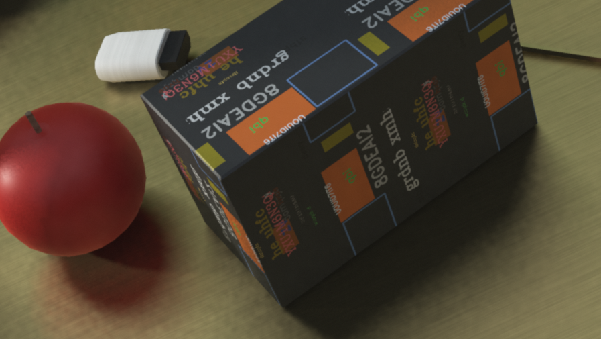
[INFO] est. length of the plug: 4.3cm.
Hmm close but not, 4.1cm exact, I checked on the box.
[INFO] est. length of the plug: 4.1cm.
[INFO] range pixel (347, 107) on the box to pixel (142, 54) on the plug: 16.3cm.
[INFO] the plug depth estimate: 60.4cm.
